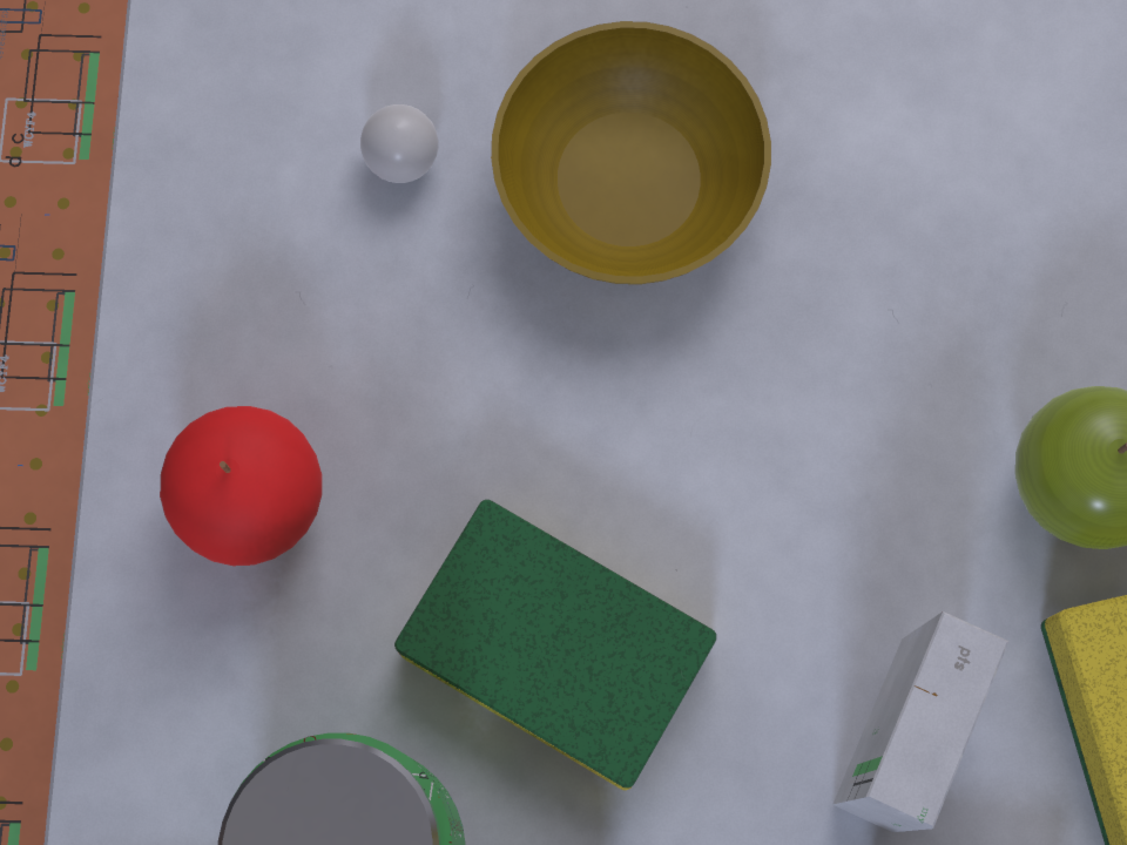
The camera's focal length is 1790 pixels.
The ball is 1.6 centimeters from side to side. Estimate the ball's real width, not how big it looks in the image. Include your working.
Real span ~ 1.6 cm (given)
So the width is 1.6 cm.
